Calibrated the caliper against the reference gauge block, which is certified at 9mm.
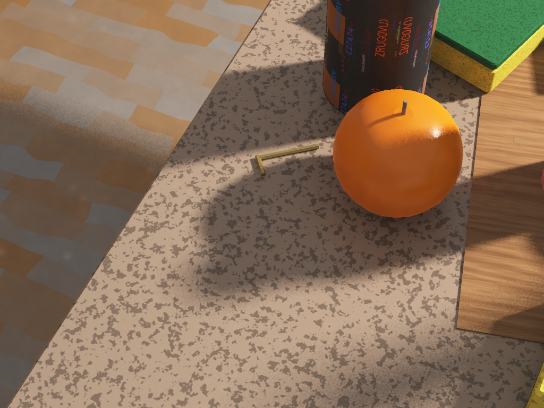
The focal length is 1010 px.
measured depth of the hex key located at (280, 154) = 620mm
